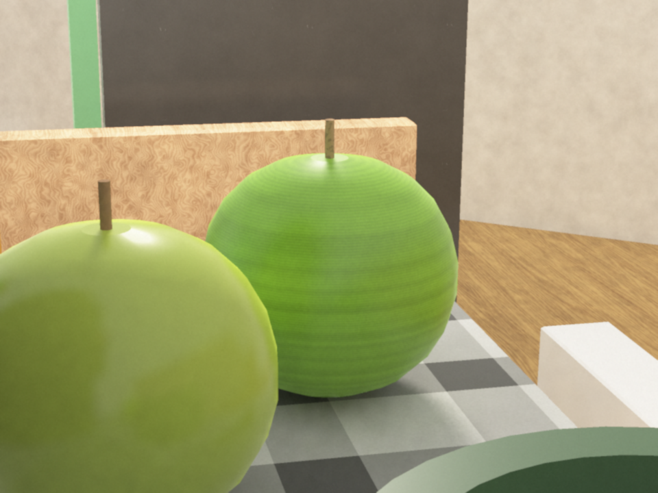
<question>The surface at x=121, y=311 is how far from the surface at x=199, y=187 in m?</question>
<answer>1.338 m</answer>
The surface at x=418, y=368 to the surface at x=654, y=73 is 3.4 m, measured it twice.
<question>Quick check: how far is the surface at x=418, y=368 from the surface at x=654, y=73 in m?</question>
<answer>3.4 m</answer>
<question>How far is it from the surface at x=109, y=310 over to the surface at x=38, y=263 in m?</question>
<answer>0.02 m</answer>
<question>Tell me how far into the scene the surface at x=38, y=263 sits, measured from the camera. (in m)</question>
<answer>0.239 m</answer>
